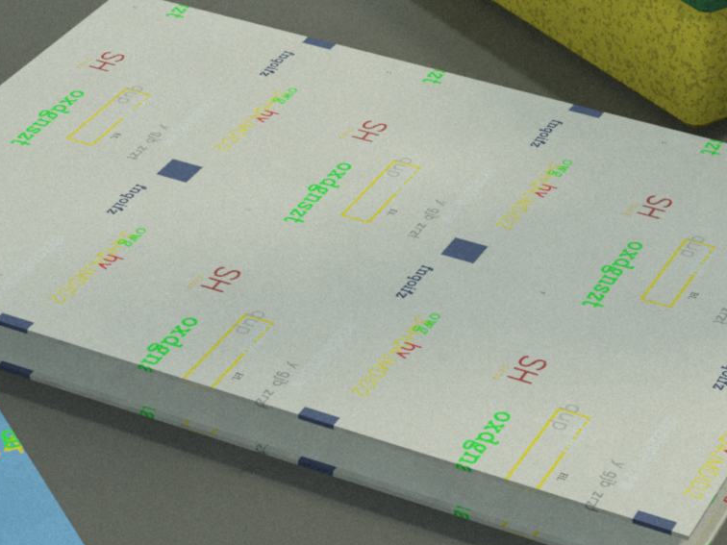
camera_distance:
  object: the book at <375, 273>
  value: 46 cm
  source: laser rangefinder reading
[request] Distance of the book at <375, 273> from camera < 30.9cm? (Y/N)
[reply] N
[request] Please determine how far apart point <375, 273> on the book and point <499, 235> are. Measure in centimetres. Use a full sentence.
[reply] As the crow flies, point <375, 273> on the book to point <499, 235> is 2.5cm.
